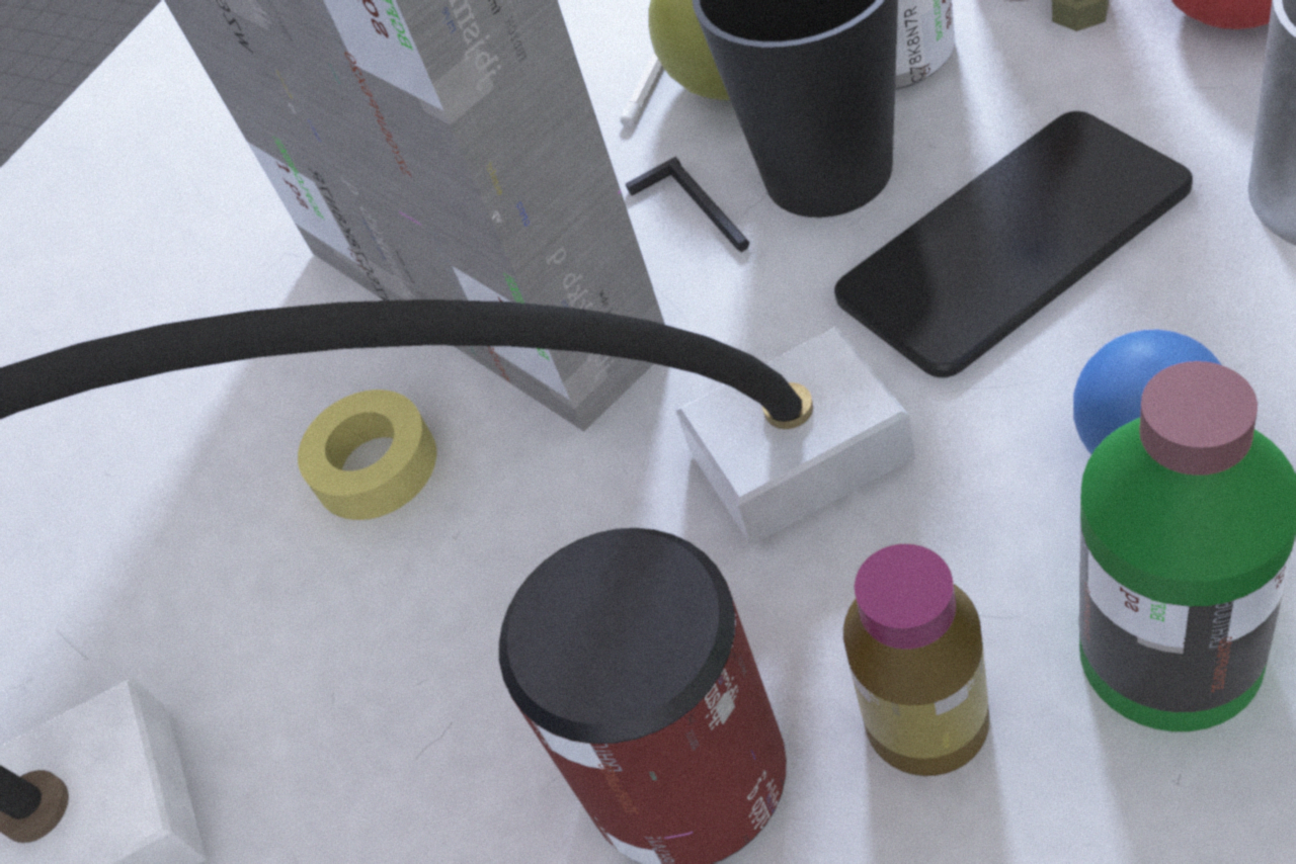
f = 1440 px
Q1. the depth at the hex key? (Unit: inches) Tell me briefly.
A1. The depth is 27.2 inches.

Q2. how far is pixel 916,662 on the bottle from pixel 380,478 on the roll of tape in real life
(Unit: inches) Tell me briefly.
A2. Straight line: 10.4 inches.

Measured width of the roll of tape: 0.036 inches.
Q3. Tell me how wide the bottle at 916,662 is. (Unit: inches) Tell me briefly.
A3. roughly 1.7 inches

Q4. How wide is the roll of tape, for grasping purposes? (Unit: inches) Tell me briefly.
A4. That 0.036 inches doesn't fit this picture. I'd estimate 2.2 inches.

